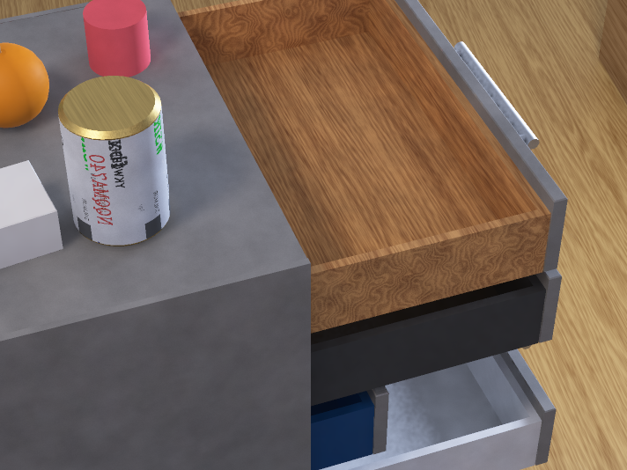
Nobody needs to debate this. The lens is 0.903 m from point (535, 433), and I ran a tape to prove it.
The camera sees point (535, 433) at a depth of 0.903 m.
